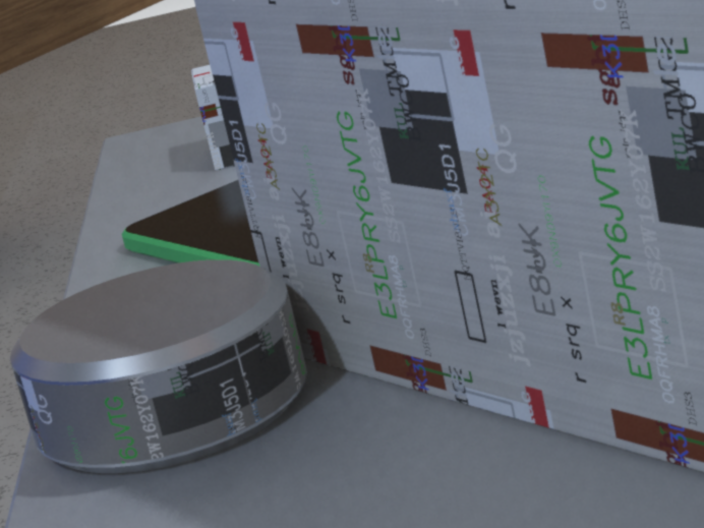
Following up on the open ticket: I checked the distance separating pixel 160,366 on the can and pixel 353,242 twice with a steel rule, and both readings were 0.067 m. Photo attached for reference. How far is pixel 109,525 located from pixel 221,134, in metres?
0.343 m
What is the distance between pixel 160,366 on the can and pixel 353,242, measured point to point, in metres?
0.067 m
